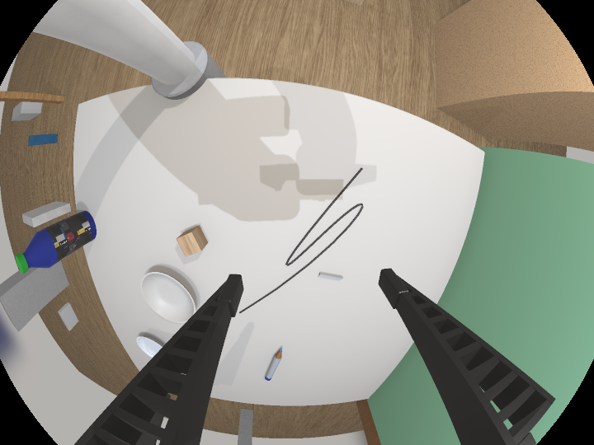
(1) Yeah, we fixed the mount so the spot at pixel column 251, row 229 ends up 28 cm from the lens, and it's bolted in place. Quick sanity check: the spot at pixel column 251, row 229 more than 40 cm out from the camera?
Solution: nope
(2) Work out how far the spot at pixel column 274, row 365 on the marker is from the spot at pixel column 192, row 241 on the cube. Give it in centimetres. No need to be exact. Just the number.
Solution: 32
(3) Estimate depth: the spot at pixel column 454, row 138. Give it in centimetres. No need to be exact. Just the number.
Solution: 25
